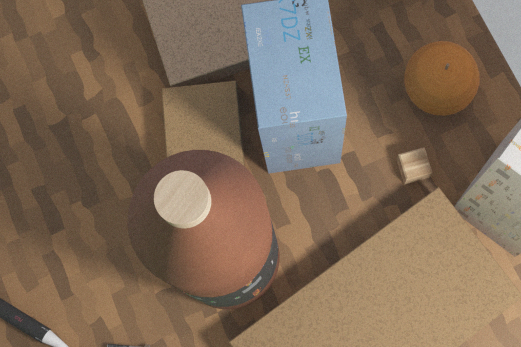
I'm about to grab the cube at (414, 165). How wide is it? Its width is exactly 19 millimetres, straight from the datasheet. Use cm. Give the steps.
Physical size = 1.9 cm (as stated)
No estimate is needed, so the answer is 1.9 cm.
